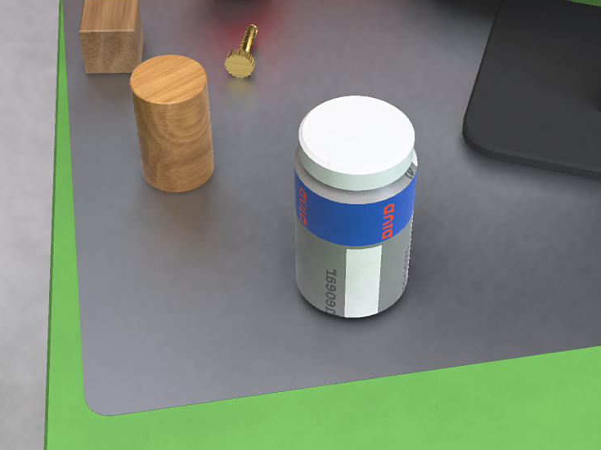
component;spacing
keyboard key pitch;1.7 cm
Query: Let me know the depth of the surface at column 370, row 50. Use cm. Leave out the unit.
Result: 82.8
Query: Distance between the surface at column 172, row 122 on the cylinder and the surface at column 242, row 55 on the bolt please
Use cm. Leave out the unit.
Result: 12.1
